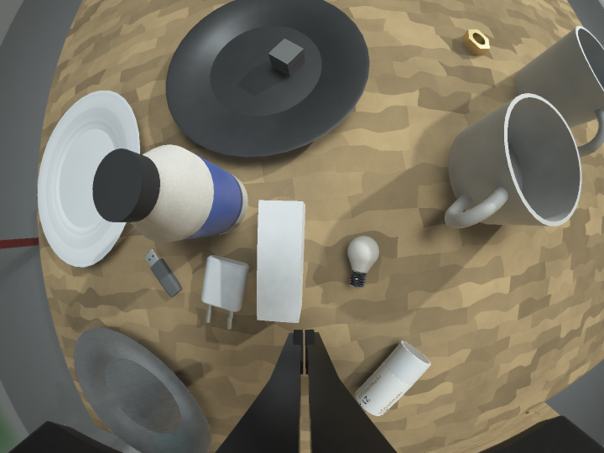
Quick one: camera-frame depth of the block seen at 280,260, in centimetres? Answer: 16.2 cm
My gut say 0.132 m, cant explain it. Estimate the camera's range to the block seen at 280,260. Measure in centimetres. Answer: 16.2 cm
